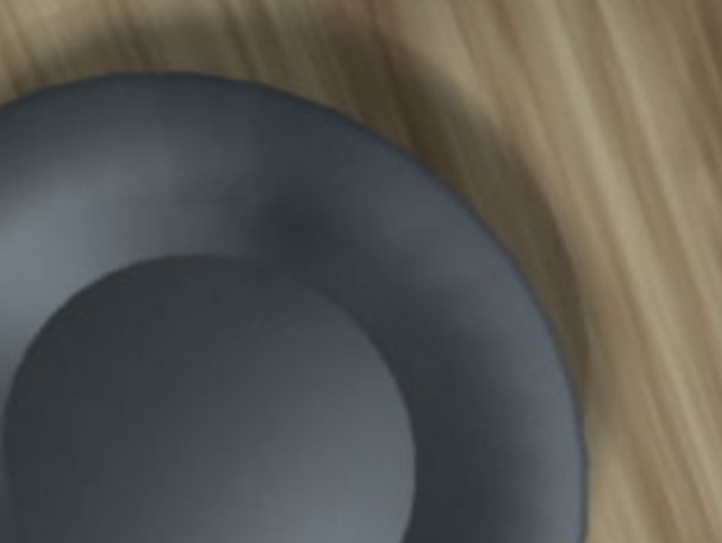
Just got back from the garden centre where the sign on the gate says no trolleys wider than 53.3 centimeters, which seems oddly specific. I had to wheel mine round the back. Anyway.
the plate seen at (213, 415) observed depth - 17.9 centimeters.
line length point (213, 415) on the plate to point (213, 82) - 7.6 centimeters.
